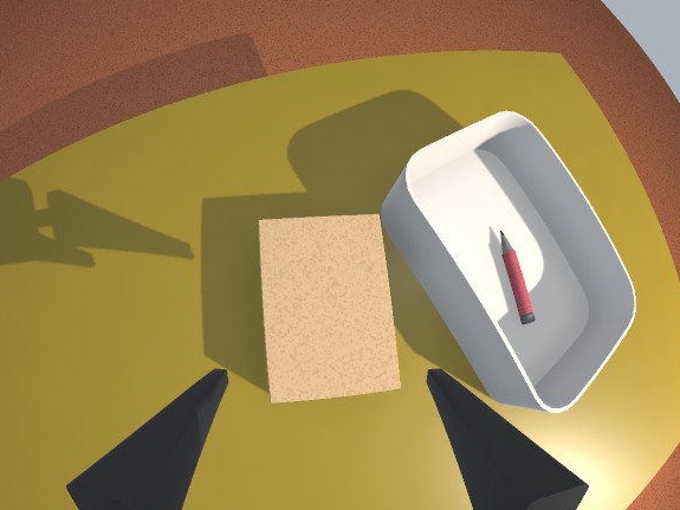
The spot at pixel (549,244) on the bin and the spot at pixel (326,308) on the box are 25.3 centimeters apart.
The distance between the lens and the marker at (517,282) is 29.4 centimeters.
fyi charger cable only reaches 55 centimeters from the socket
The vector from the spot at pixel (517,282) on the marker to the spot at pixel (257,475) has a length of 27.9 centimeters.
